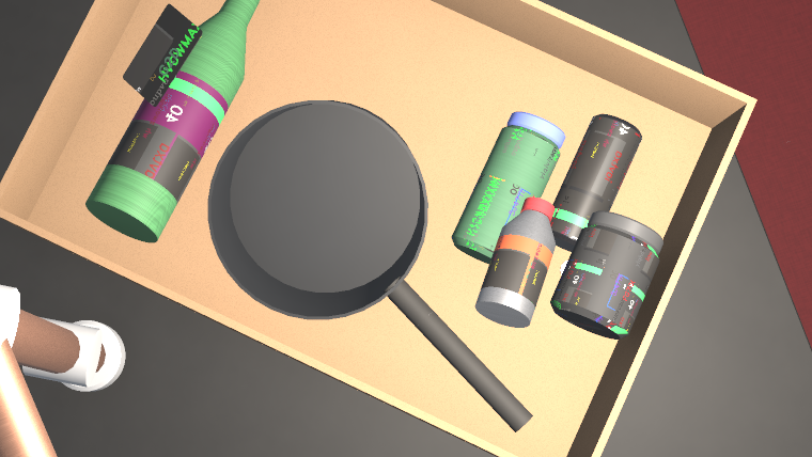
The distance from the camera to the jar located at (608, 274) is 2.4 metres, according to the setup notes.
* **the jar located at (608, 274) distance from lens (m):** 2.4
